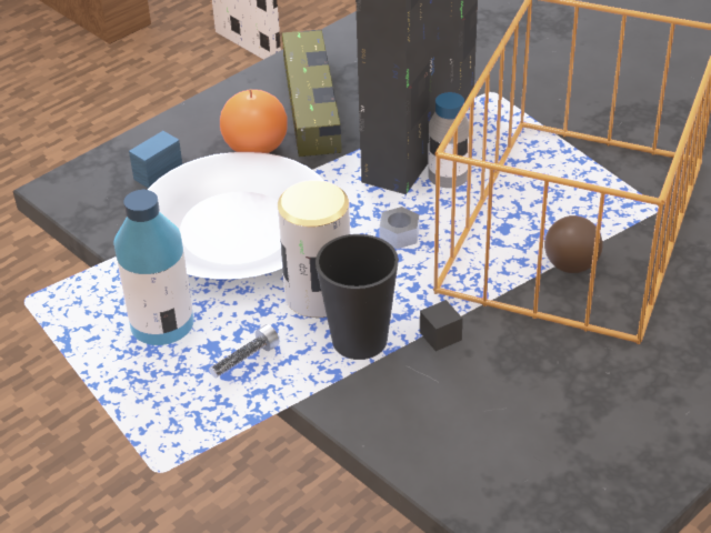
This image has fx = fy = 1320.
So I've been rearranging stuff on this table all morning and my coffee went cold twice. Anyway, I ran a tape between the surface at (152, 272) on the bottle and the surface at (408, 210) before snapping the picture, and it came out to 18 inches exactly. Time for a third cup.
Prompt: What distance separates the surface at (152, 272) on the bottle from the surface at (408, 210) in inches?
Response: 18 inches

